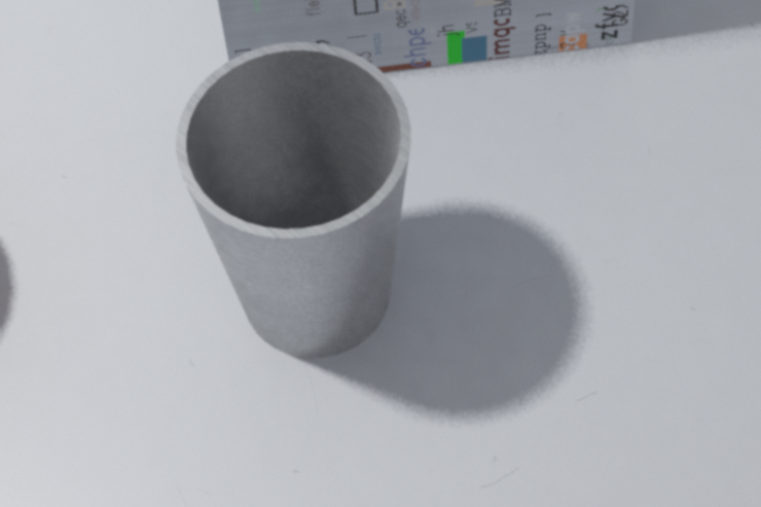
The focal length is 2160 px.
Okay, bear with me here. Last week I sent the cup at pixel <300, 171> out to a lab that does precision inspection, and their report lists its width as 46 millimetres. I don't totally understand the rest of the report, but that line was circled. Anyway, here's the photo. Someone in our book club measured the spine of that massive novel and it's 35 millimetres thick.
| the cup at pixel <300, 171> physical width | 46 millimetres |
